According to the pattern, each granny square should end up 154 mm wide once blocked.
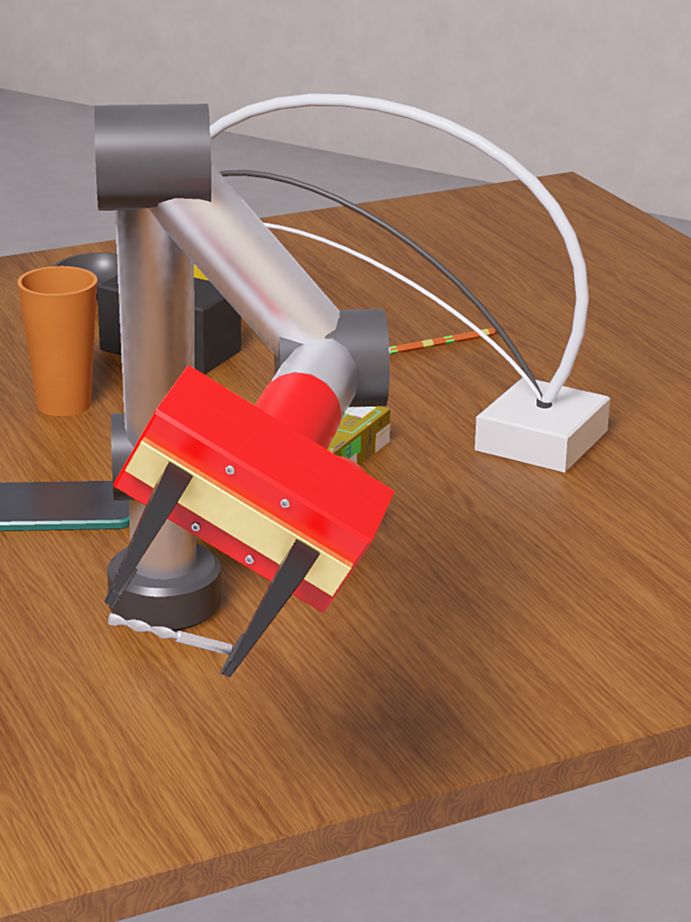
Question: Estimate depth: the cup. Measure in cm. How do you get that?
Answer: Physical span ~ 5.6 cm
Opposite edges: (27, 341), (94, 341)
Span in the image = 94 - 27 = 67 px
Focal length ~ 2050 px
Distance from the camera = focal length * physical span / span in the image = 2050 * 5.6 / 67 = 171.3 cm
